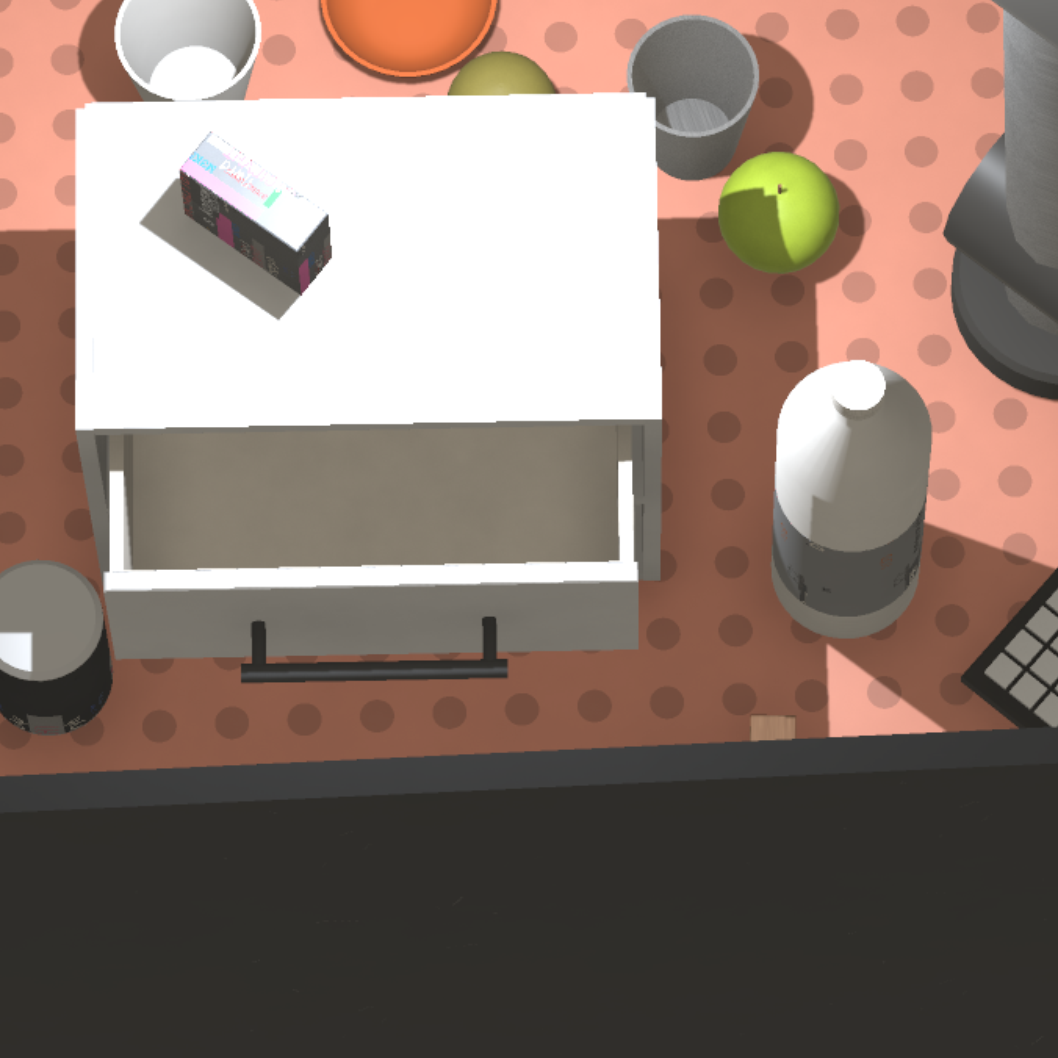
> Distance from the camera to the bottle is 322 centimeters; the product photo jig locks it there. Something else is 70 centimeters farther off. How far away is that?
392 centimeters
